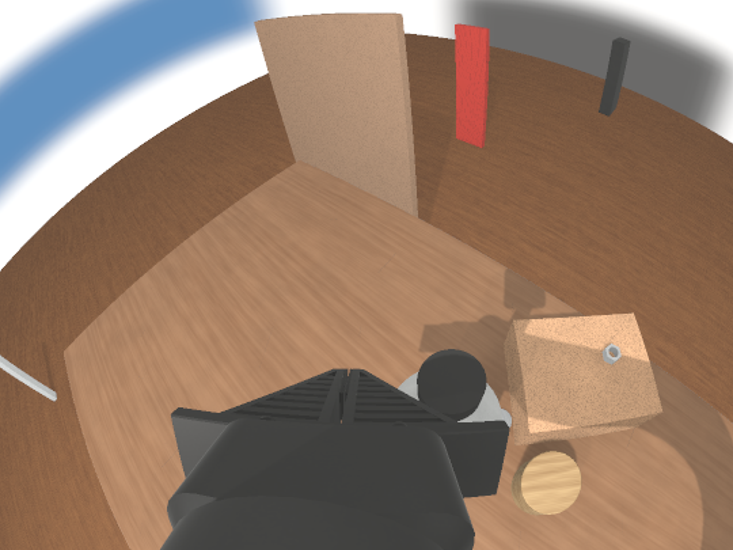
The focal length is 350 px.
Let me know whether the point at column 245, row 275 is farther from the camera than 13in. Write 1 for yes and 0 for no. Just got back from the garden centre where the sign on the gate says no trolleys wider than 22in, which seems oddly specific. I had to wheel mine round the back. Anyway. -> 1
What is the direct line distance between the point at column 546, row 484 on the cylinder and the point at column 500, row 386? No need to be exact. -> Estimated: 5in.
